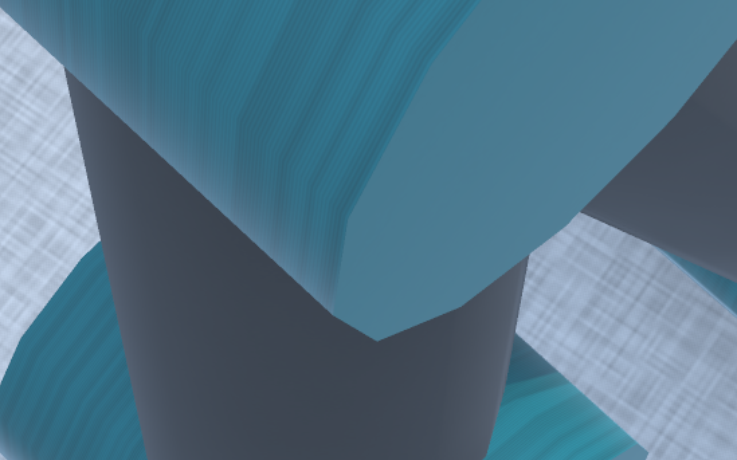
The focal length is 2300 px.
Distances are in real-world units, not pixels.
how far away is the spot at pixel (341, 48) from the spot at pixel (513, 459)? 193mm
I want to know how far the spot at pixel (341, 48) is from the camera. 185mm
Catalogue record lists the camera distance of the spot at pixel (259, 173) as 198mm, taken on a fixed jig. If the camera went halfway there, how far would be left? 99mm
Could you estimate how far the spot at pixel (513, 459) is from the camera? 369mm
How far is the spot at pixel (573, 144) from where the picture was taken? 227mm
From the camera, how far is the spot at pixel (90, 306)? 382mm
